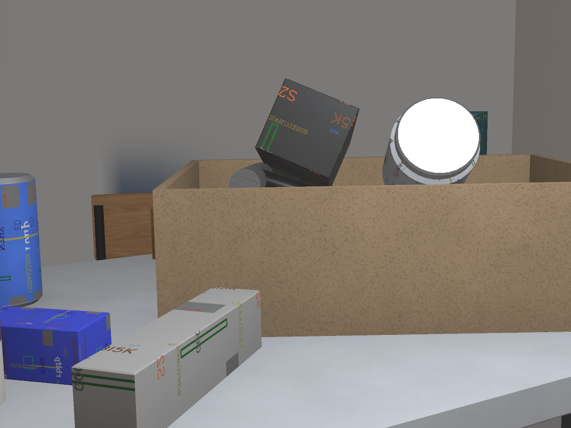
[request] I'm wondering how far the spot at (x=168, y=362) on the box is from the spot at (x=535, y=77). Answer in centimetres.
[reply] ~539.6 centimeters
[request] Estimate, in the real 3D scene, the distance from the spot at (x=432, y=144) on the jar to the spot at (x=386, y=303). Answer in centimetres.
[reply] ~17.2 centimeters
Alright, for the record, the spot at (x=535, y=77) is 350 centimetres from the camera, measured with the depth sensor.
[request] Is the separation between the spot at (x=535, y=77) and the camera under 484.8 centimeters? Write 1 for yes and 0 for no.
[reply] 1
